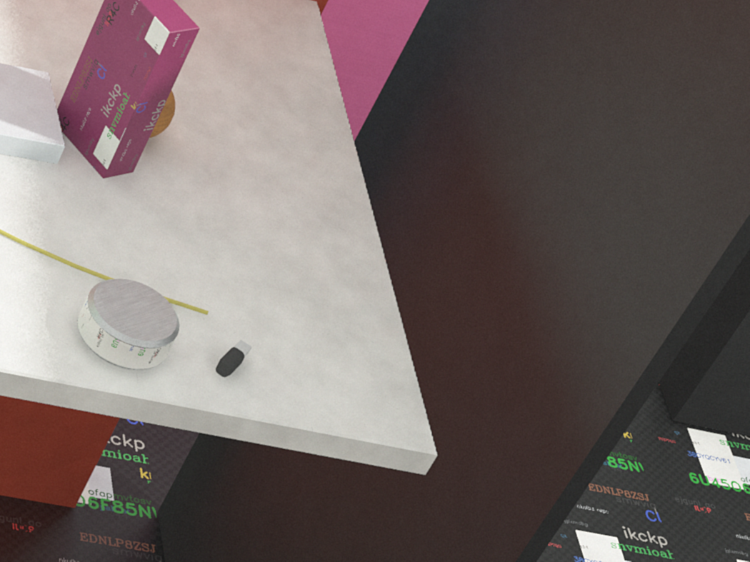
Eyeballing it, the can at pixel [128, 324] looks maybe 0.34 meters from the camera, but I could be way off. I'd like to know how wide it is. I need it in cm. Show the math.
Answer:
Depth ≈ 208.3 cm
Opposite edges: (85, 302), (171, 345)
Size in the image = sqrt((171 - 85)^2 + (345 - 302)^2) = 96 px
Focal length ≈ 2420 px
Physical size = depth * size in the image / focal length = 208.3 * 96 / 2420 = 8.3 cm
